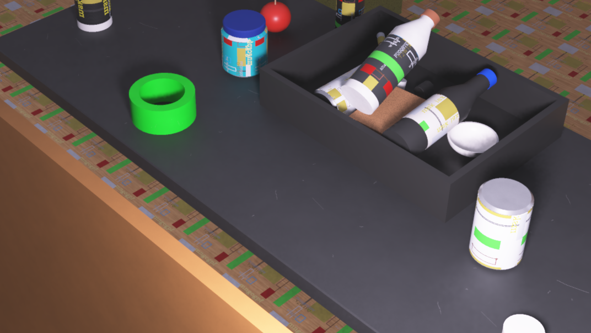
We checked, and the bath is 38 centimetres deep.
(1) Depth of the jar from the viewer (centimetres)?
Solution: approximately 168 centimetres
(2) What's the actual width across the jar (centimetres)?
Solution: approximately 8 centimetres
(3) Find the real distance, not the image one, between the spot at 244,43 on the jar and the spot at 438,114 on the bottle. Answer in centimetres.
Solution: approximately 37 centimetres
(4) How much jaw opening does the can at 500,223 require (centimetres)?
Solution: approximately 7 centimetres
